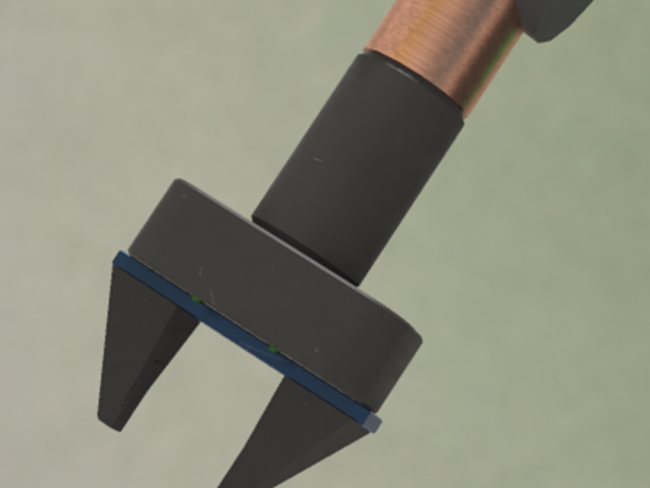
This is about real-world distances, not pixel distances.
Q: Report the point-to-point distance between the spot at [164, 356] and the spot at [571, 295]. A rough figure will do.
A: About 1.05 meters.
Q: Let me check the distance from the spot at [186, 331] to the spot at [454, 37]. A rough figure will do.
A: About 0.14 meters.
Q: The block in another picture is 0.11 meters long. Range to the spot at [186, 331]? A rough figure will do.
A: About 0.81 meters.
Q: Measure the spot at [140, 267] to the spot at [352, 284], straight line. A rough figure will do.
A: About 0.08 meters.
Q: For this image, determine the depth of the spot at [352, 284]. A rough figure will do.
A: About 0.76 meters.
